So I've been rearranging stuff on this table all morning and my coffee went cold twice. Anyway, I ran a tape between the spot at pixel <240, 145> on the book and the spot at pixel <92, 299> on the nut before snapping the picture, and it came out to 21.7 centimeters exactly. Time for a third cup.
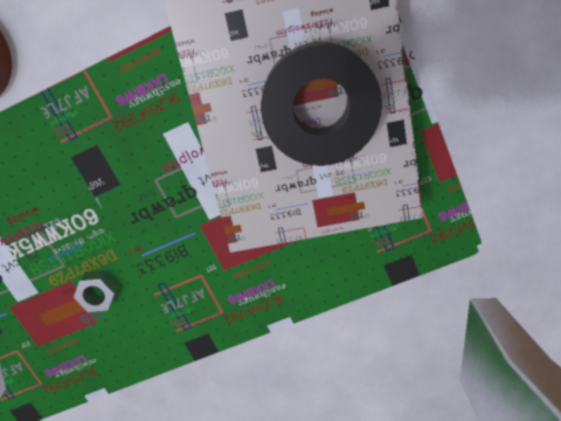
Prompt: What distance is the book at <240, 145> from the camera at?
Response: around 44.9 centimeters

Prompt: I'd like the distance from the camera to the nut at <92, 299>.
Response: around 53.7 centimeters

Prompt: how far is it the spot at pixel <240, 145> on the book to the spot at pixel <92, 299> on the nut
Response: 21.7 centimeters

